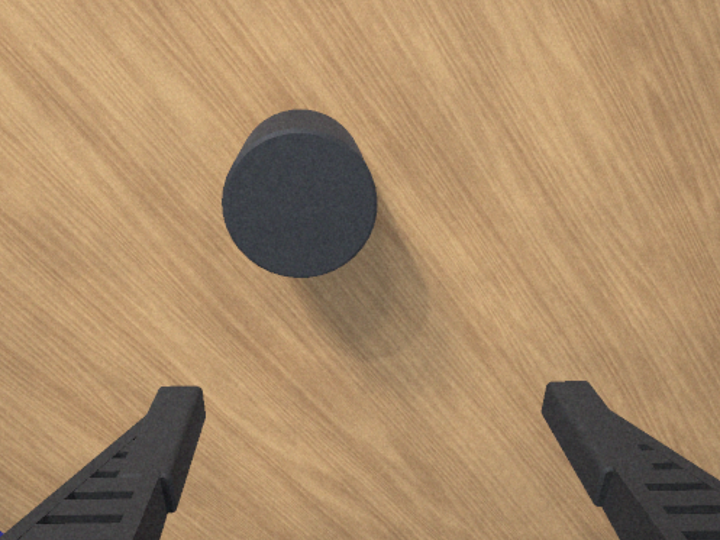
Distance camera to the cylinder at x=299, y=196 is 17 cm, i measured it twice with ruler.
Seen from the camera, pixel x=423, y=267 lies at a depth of 24 cm.
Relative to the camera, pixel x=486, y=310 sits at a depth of 25.3 cm.
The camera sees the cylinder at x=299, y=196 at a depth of 17 cm.
